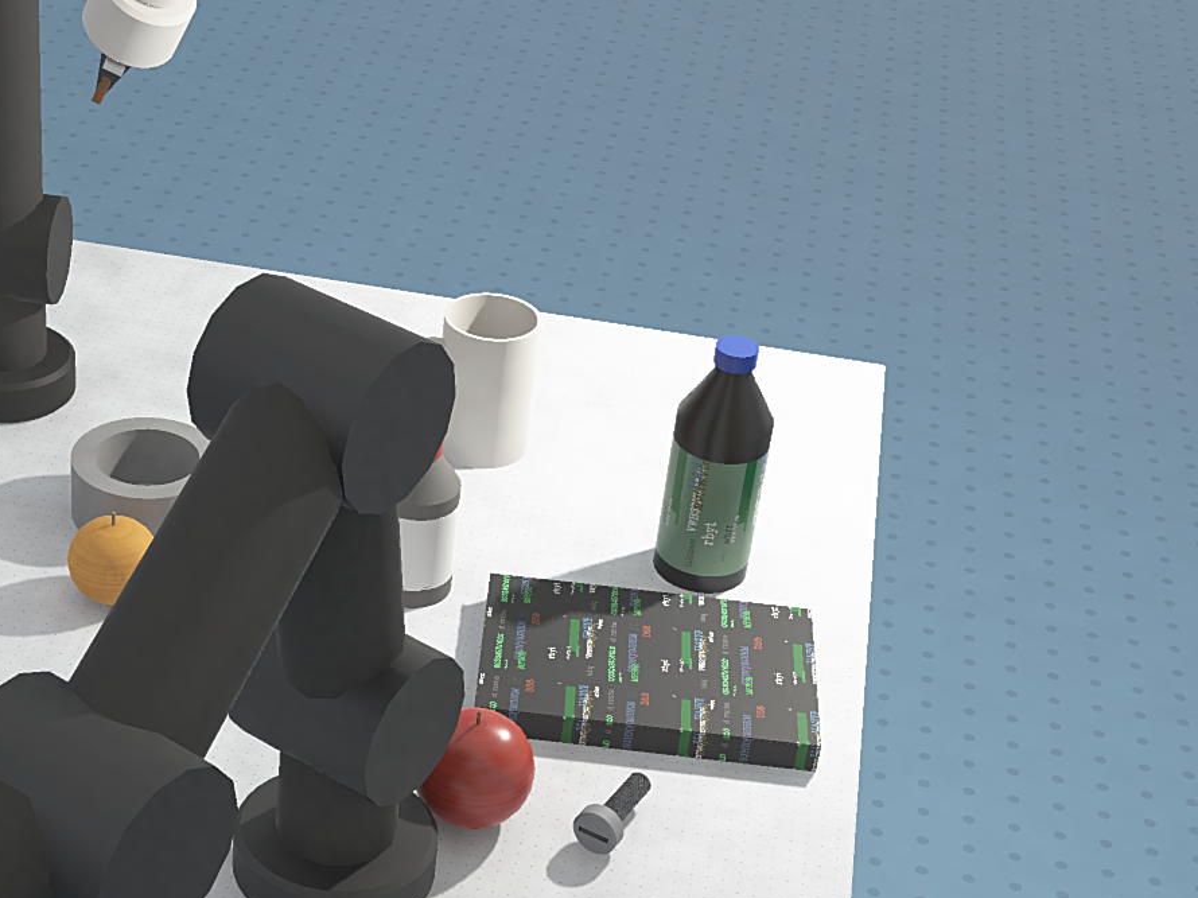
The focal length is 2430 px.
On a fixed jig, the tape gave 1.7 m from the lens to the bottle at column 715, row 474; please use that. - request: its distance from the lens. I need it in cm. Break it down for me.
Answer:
Depth ≈ 170.0 cm, as given
Answer: 170.0 cm
